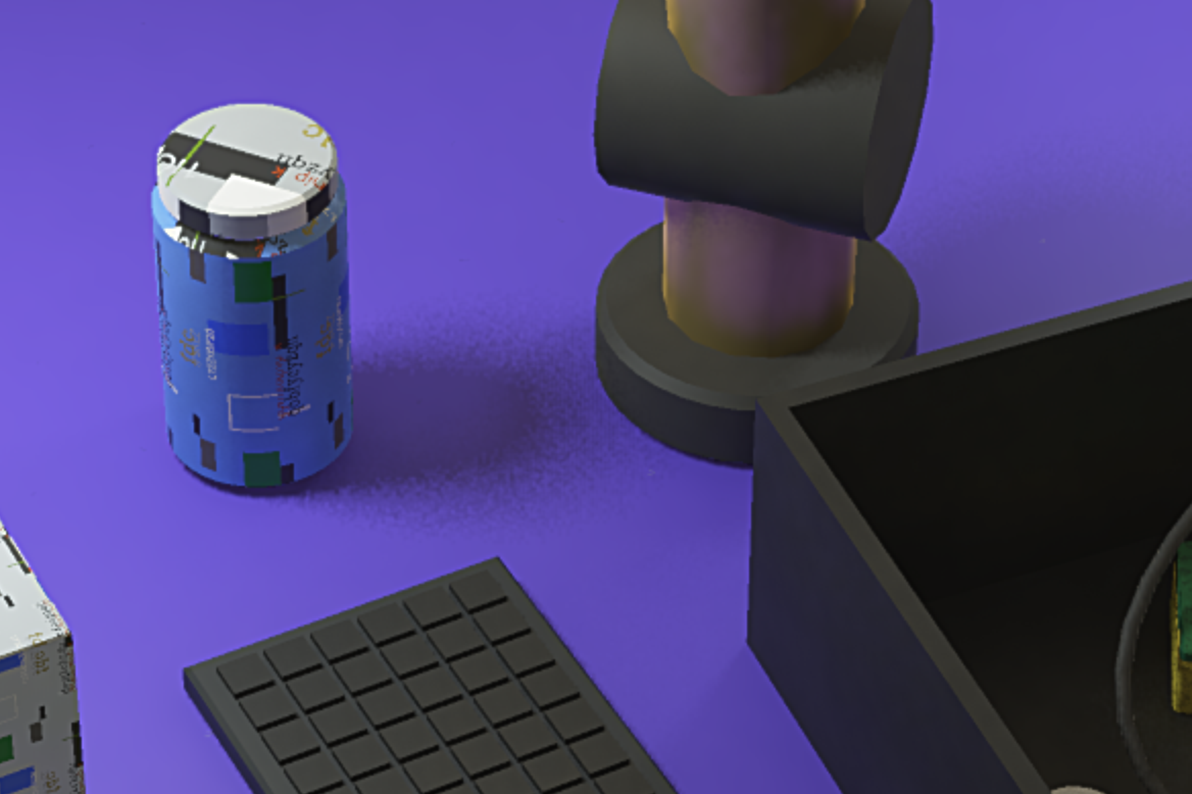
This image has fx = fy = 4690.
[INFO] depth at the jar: 1.74 meters.
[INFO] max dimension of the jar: 0.15 meters.
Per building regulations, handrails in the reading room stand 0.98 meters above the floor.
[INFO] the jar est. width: 0.07 meters.
